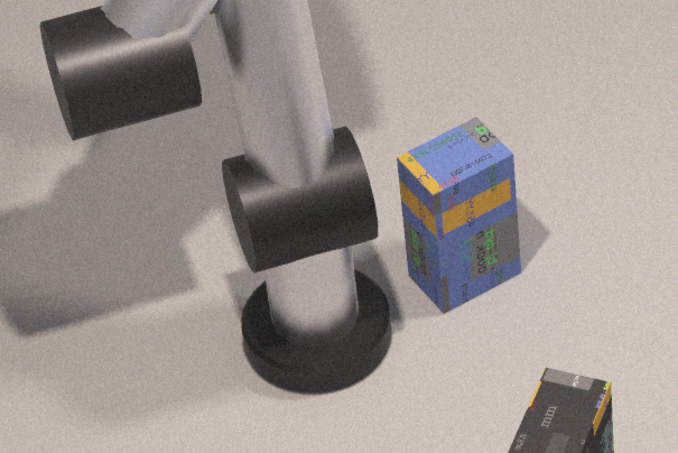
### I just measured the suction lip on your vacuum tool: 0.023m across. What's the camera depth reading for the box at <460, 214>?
Roughly 3.18m.

